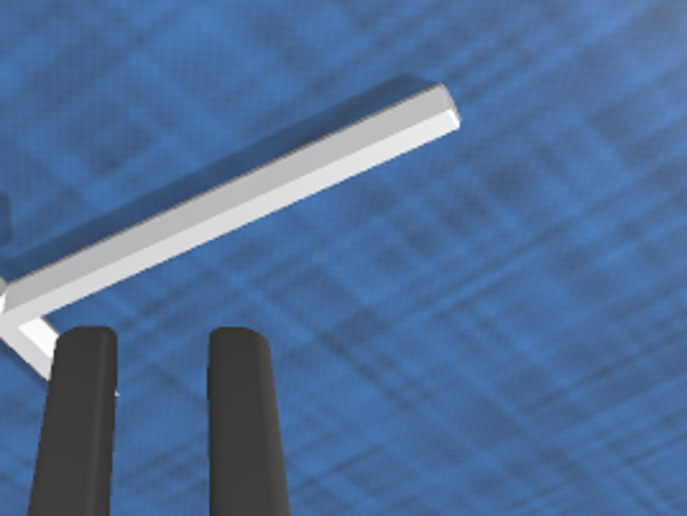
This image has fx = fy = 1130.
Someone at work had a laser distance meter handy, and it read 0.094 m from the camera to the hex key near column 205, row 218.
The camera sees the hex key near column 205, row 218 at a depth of 0.094 m.
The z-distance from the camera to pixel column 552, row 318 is 0.113 m.
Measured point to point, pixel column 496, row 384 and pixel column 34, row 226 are 0.05 m apart.
